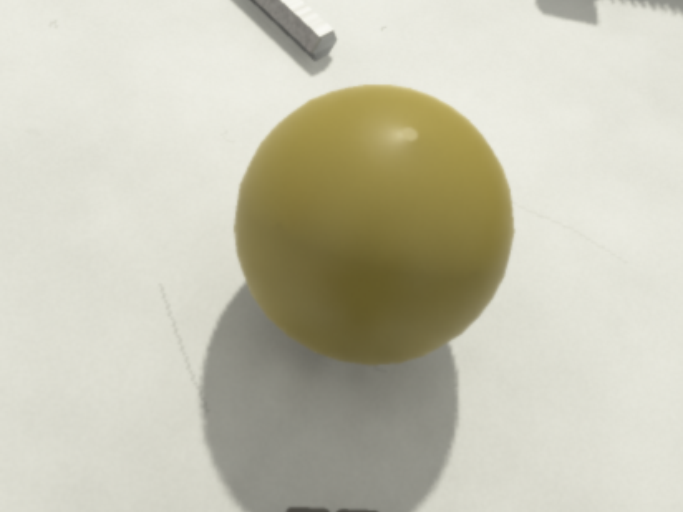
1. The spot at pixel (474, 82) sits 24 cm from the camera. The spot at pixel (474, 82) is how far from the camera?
24 cm
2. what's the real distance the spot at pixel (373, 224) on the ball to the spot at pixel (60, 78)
11.9 cm
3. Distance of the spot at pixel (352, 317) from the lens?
14.1 cm
